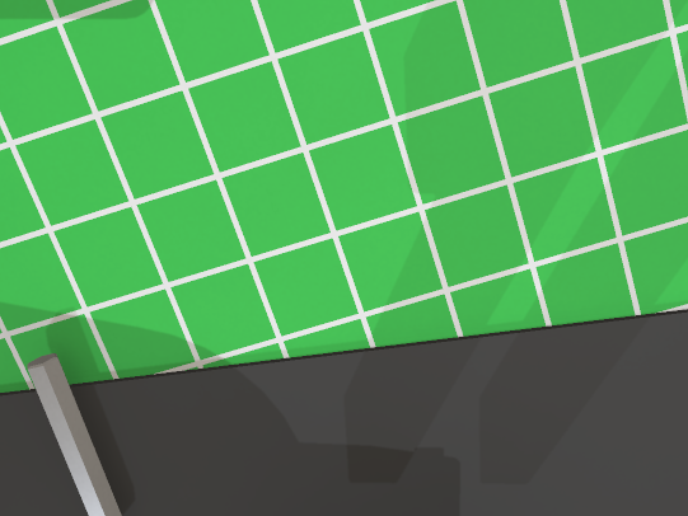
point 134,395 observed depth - 126 mm
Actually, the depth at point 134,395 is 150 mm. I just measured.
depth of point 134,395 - 150 mm
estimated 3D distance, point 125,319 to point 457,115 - 77 mm
